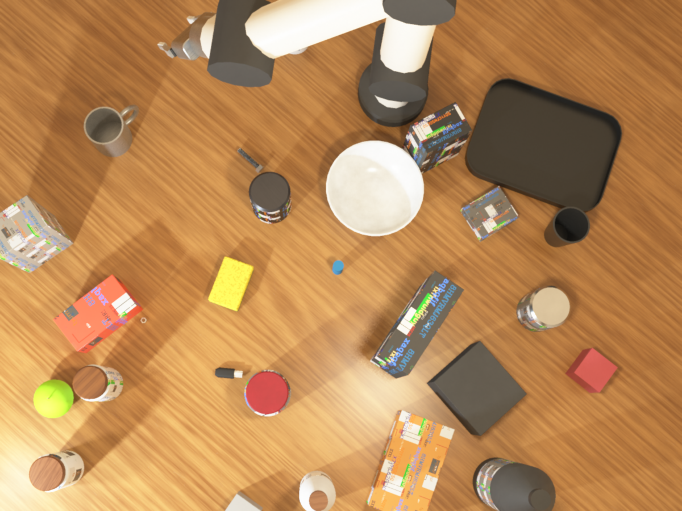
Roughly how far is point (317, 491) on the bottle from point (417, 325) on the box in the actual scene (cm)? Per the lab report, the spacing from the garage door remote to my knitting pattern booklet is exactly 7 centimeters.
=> 31 centimeters.
